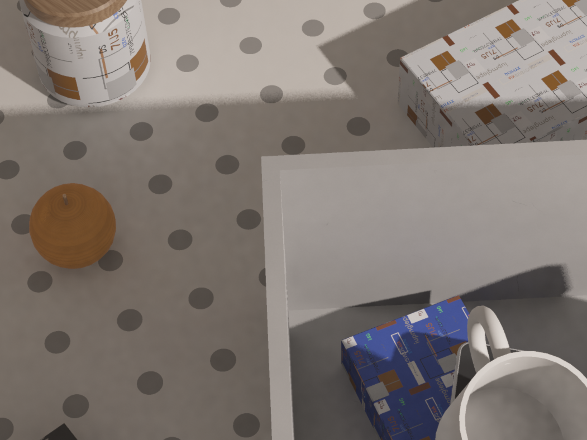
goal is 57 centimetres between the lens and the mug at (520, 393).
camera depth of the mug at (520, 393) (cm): 87.4
